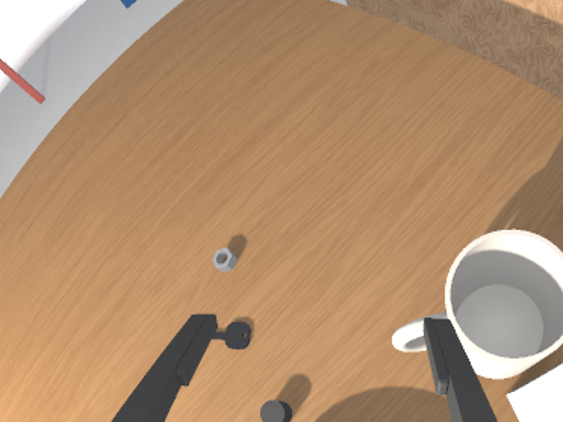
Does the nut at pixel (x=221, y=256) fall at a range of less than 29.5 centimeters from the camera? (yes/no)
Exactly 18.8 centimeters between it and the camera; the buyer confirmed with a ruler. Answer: yes
